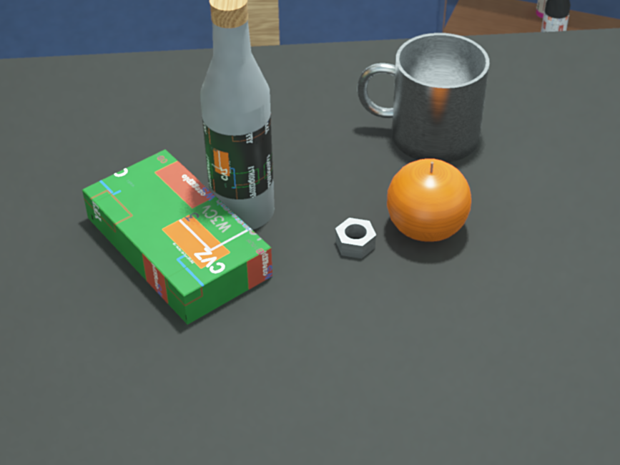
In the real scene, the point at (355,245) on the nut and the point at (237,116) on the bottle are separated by 0.161 m, point to point.
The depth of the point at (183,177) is 1.021 m.
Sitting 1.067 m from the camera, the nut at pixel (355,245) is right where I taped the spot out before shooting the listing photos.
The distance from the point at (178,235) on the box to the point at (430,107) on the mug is 0.292 m.
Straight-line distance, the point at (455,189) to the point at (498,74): 0.292 m.
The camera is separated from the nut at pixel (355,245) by 1.067 m.
